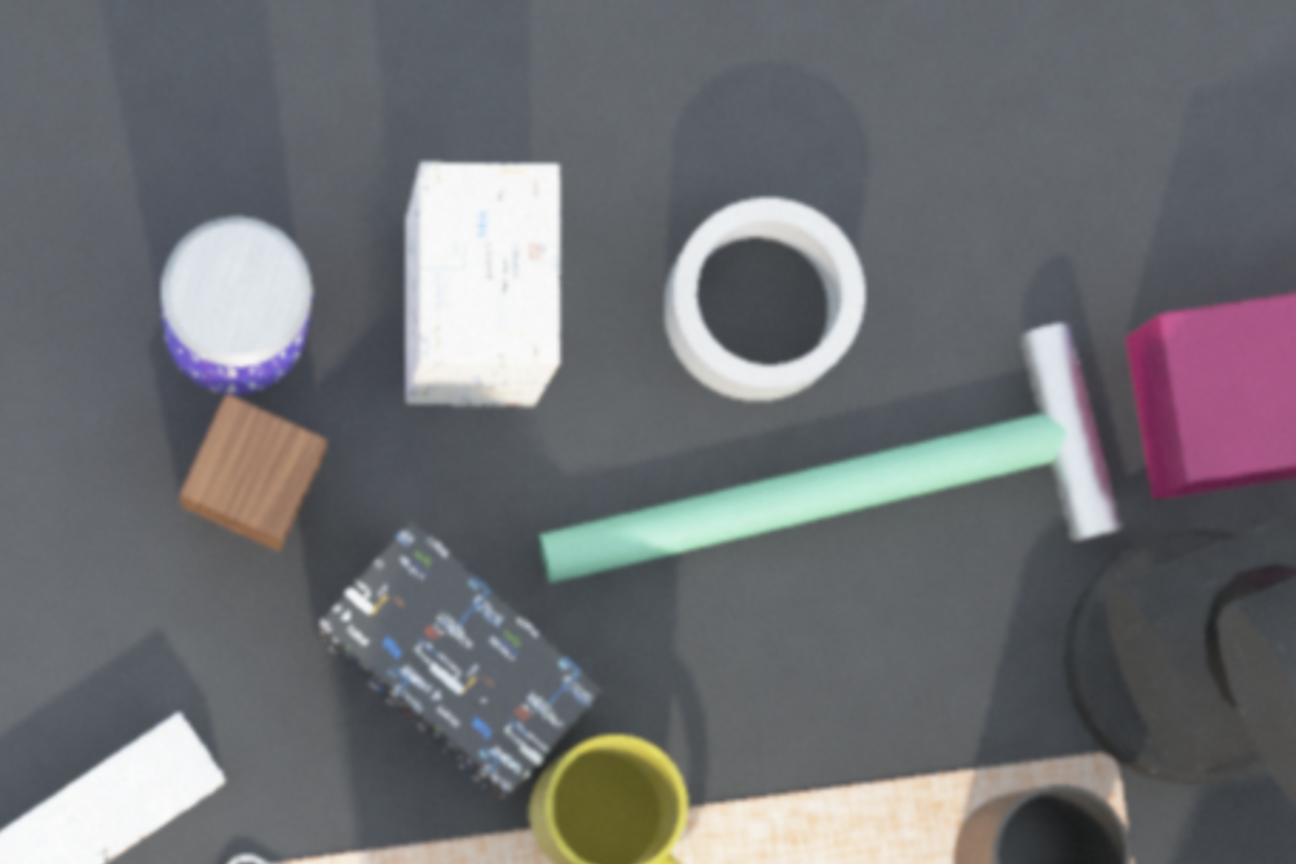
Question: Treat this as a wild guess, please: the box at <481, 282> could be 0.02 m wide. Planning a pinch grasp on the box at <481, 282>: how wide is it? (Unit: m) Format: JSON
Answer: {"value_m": 0.07}

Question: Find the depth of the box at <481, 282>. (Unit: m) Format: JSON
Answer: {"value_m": 1.97}

